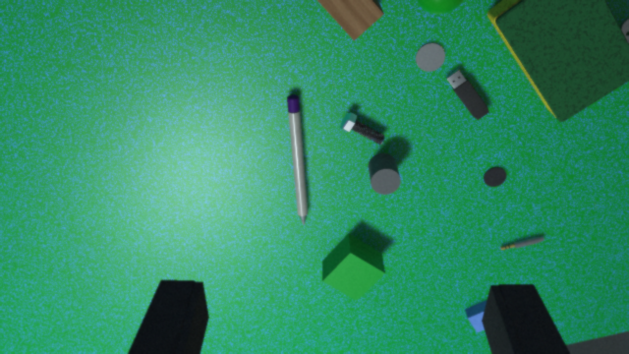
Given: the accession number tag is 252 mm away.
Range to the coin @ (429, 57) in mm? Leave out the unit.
438
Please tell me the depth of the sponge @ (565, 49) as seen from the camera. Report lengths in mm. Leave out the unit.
407
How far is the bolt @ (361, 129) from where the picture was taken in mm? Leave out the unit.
462
